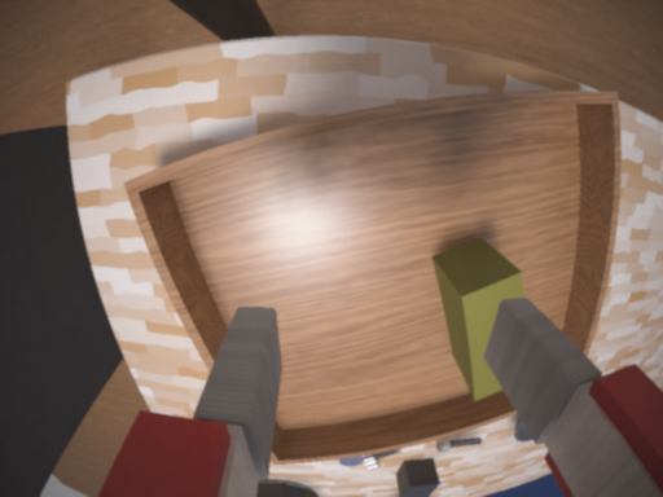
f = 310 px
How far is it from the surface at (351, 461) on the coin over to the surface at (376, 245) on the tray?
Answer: Approximately 8.7 inches
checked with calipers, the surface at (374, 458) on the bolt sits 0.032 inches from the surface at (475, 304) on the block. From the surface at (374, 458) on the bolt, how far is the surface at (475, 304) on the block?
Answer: I think there's been a mix-up: it looks like 7.1 inches, not 0.032 inches.
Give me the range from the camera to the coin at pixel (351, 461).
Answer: Approximately 9.8 inches
